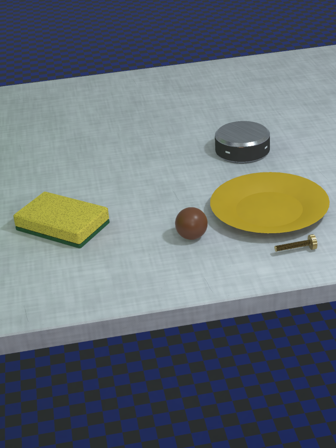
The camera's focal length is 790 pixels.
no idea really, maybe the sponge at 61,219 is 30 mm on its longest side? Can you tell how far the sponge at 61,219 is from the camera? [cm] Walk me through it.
Real size: about 11.6 cm
Edge pixels: (20, 209), (101, 229)
Apparent size = sqrt((101 - 20)^2 + (229 - 209)^2) = 83 px
Distance = focal length * real size / apparent size = 790 * 11.6 / 83 = 110.4 cm
